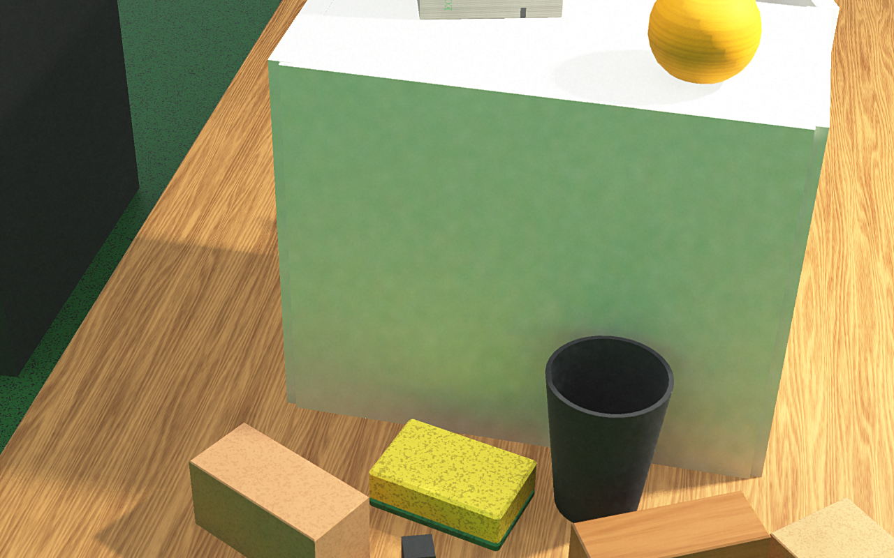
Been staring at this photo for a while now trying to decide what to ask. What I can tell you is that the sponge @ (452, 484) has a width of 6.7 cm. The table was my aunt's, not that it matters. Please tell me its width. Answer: The stated value is 6.7 cm.
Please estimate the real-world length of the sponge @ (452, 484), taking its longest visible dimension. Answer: 10.2 cm.
